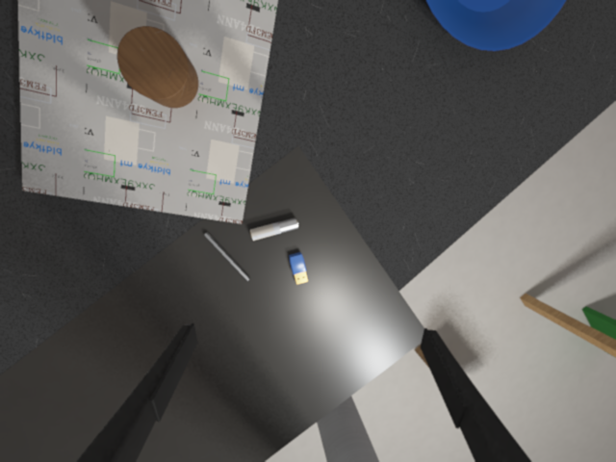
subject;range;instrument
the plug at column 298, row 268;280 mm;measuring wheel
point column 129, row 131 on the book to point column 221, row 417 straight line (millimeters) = 306
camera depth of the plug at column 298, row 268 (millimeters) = 280
